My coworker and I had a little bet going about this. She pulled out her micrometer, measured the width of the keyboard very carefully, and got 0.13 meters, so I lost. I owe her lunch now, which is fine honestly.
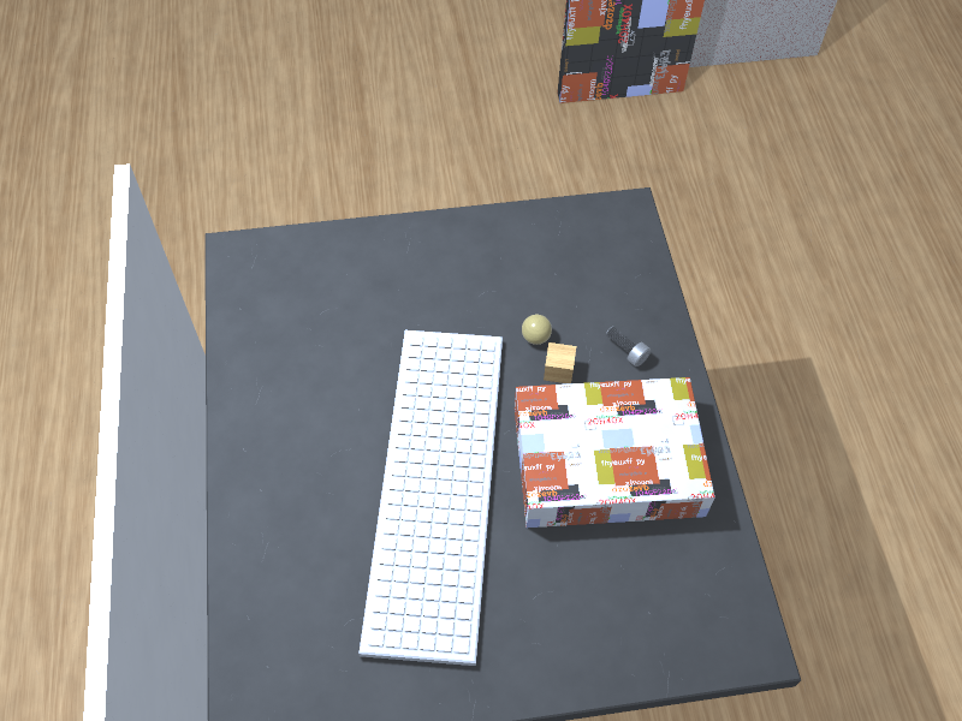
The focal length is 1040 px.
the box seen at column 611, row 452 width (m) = 0.22
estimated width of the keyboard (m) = 0.13
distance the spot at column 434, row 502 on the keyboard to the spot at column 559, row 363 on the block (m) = 0.25
